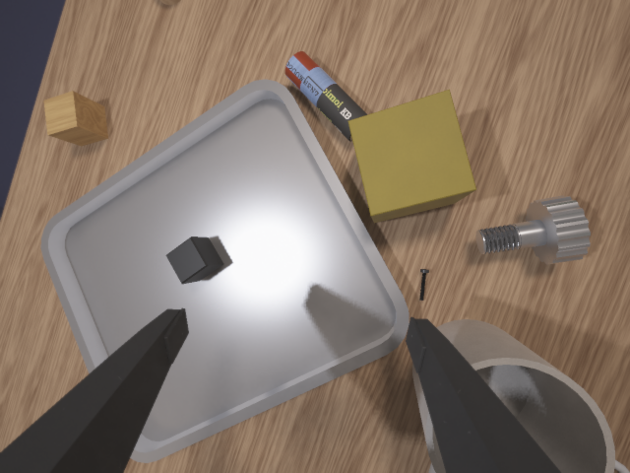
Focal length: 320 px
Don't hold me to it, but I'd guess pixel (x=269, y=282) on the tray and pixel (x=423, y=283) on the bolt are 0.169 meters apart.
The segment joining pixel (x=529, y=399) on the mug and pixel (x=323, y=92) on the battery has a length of 0.238 meters.
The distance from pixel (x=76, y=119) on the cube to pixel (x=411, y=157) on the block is 0.259 meters.
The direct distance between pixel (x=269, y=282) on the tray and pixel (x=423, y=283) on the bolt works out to 0.111 meters.
